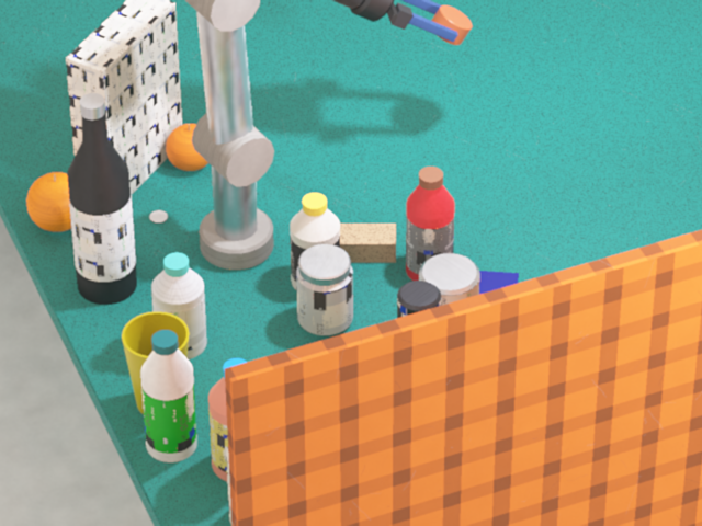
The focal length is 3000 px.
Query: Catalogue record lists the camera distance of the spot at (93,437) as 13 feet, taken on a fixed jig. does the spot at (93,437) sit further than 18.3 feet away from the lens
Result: no
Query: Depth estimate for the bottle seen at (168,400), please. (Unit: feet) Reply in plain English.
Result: The distance between the lens and the bottle seen at (168,400) is 9.7 feet.
